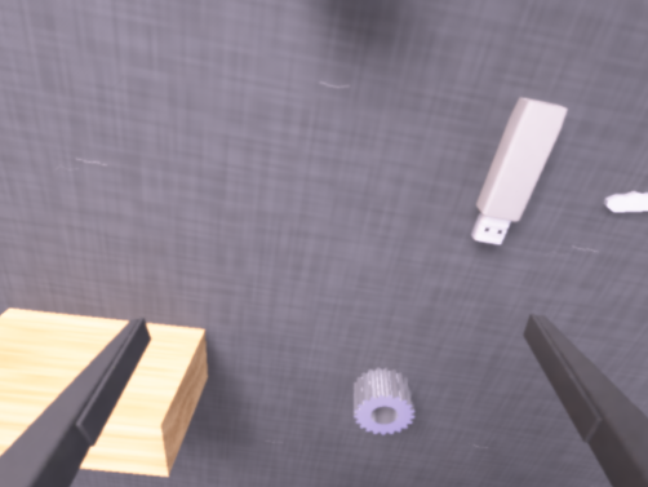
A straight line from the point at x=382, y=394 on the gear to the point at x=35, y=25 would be 0.17 m long.
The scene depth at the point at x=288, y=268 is 0.15 m.
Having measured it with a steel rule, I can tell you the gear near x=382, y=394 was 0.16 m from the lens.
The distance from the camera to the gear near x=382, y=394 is 0.16 m.
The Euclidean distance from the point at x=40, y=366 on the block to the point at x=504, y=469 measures 0.22 m.
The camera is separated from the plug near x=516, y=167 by 0.11 m.
